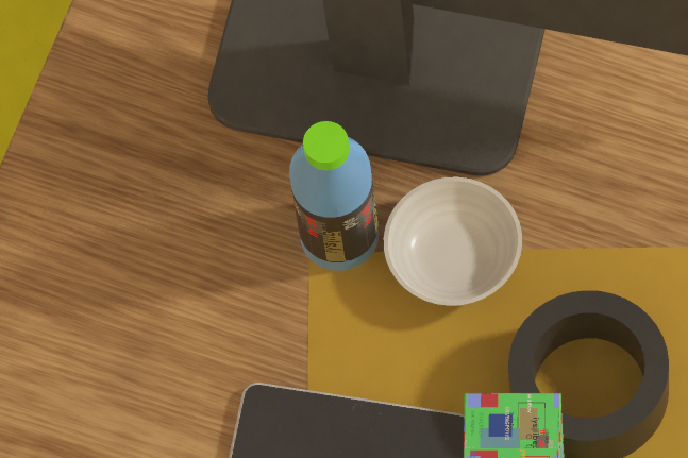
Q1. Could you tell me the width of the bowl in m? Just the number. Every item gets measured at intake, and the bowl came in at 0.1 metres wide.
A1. 0.1

